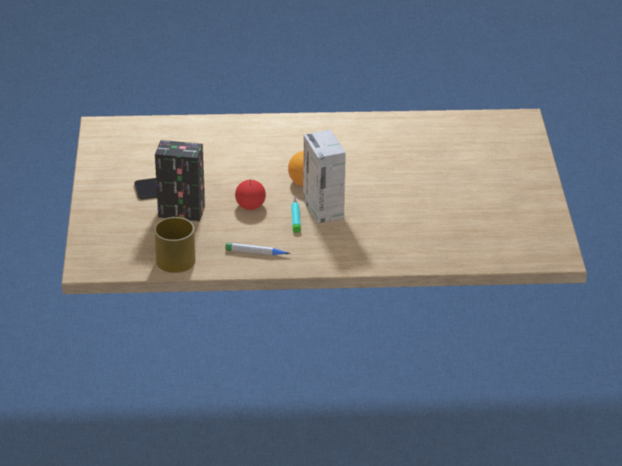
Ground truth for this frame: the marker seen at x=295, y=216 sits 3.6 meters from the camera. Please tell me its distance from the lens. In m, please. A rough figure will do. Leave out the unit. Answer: 3.6
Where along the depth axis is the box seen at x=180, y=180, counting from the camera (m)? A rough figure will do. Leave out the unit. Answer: 3.6
